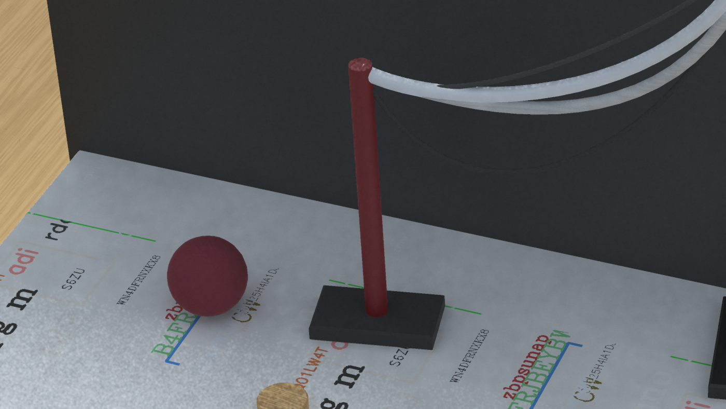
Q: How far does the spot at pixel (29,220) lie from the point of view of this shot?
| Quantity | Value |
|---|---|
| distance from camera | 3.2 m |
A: You said it's 3.2 m.
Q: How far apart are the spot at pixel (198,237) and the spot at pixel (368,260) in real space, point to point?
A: I get 0.2 m.
